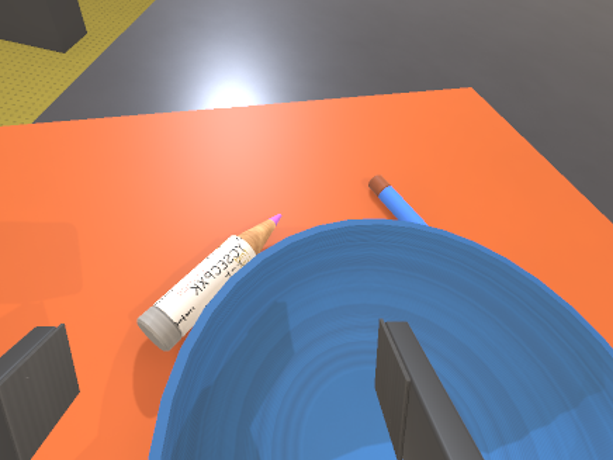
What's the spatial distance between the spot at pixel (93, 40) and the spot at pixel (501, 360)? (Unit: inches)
78.4 in
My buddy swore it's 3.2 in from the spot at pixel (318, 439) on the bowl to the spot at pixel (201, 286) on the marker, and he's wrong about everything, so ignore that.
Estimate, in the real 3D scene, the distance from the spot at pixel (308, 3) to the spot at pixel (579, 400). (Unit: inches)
15.9 in
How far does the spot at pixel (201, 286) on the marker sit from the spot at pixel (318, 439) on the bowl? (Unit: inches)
2.9 in
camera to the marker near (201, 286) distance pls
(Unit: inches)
6 in
